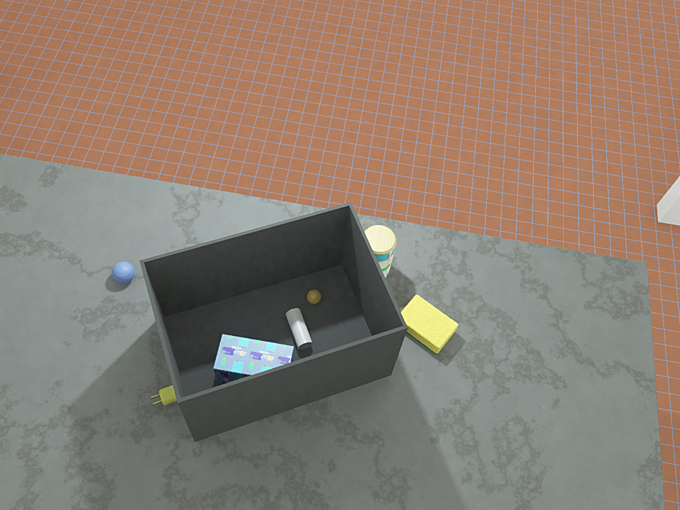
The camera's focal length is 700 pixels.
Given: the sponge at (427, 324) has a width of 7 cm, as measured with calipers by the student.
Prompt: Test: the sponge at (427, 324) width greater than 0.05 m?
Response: Yes.

